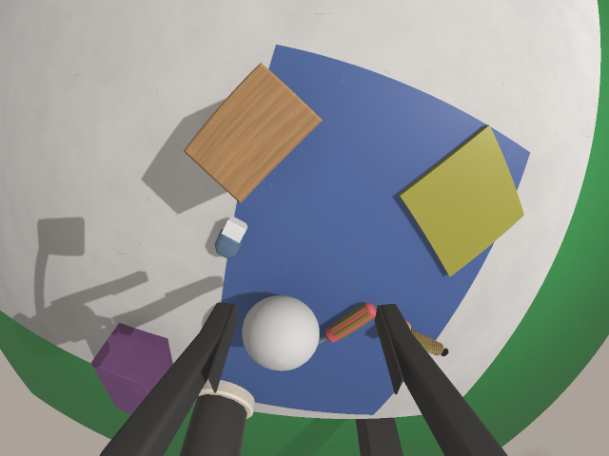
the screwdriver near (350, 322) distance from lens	24 cm
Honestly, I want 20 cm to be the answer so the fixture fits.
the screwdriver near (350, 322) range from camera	24 cm
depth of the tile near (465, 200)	20.3 cm
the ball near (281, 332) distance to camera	19 cm
